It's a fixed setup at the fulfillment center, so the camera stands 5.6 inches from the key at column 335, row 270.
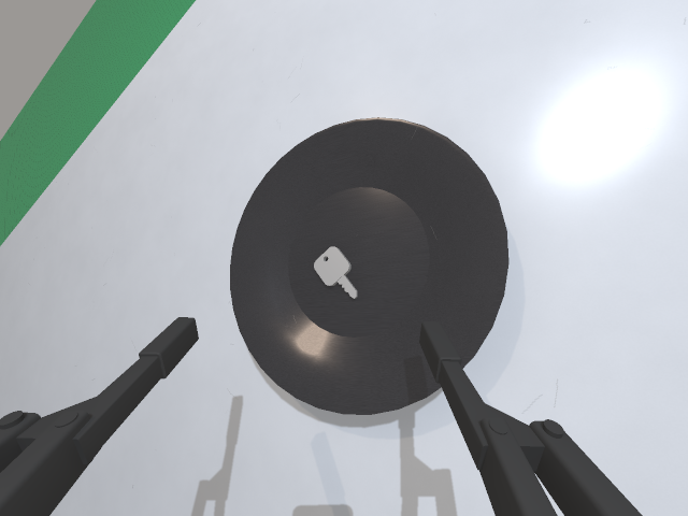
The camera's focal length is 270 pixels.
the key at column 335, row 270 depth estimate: 5.6 inches
